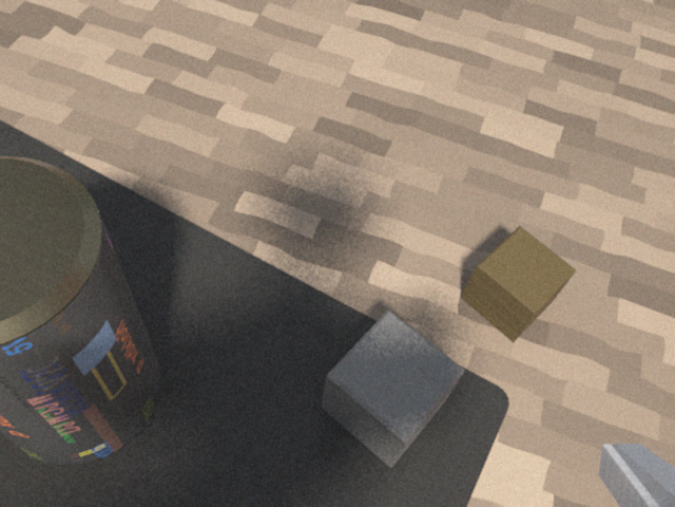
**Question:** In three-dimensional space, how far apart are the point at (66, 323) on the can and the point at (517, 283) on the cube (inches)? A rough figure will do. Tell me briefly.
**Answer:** Roughly 8 inches in a straight line.

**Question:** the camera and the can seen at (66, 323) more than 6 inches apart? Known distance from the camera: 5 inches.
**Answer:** Nope

